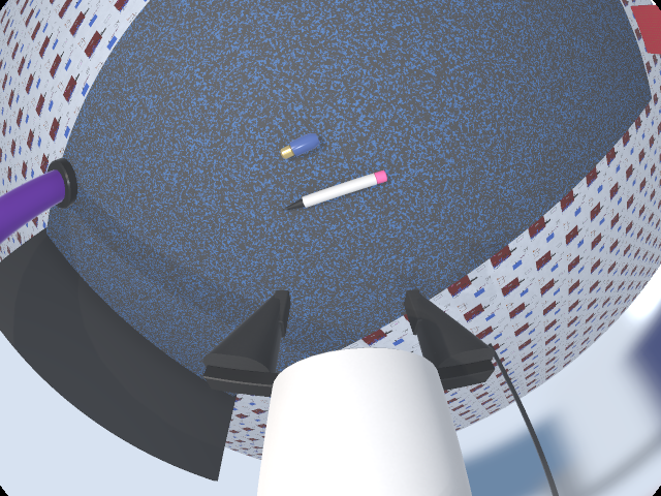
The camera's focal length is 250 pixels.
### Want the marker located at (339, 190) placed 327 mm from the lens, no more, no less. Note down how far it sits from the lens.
277 mm

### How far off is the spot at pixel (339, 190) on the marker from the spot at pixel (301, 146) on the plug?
65 mm

